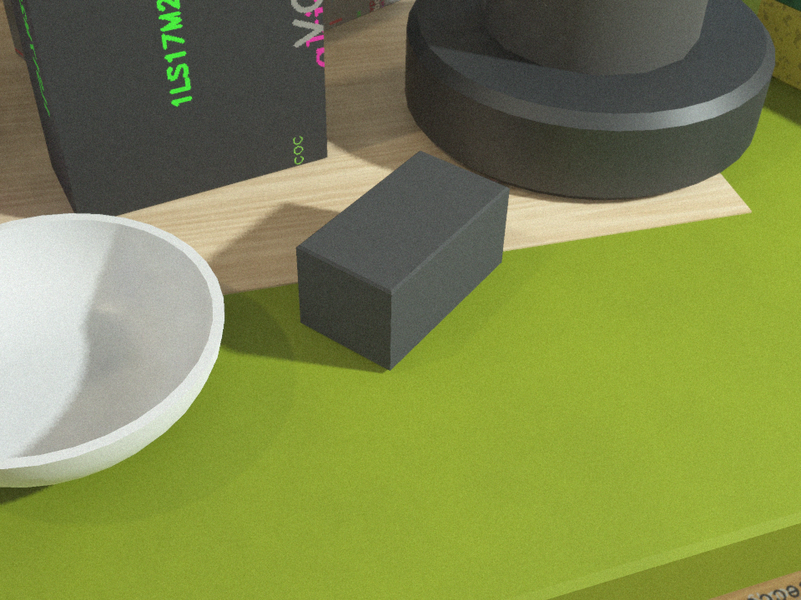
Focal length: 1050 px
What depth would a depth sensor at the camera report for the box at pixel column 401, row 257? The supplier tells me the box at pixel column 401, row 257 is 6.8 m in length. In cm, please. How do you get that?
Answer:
6.8 m can't be right, so I'll go by the picture.
True span ≈ 6.8 cm
Opposite edges: (319, 331), (479, 176)
Apparent span = √((479 - 319)² + (331 - 176)²) = 223 px
Depth = focal length · true span / apparent span = 1050 · 6.8 / 223 = 32.0 cm
